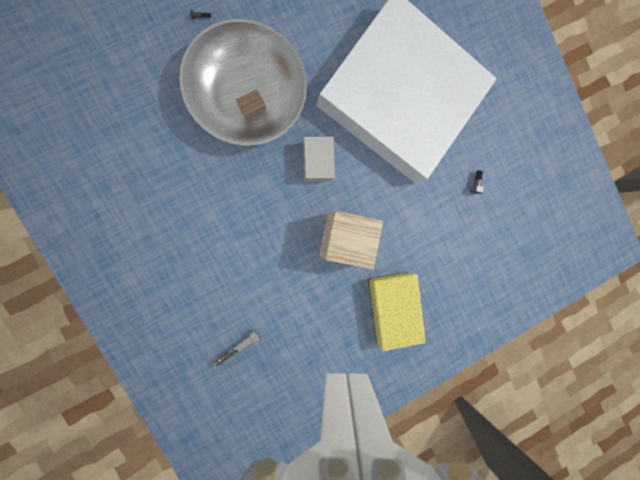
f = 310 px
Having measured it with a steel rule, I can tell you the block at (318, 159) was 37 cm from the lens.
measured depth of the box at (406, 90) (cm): 37.2
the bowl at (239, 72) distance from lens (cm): 37.6
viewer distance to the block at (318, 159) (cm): 37
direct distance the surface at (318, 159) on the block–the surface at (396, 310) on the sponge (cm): 21.2
